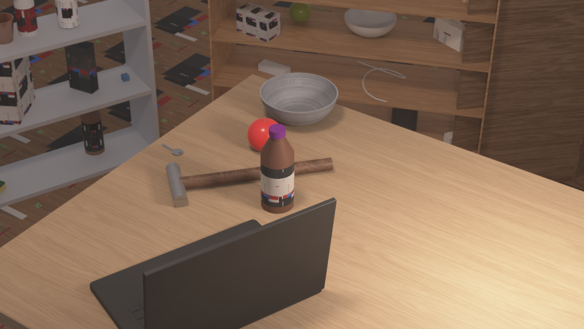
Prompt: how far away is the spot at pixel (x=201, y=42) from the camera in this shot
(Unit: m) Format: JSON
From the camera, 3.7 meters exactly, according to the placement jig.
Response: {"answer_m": 3.7}

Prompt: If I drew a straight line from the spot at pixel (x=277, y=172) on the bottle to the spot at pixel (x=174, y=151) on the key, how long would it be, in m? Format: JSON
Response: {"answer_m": 0.26}

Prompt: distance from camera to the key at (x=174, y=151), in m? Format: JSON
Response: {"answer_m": 1.75}

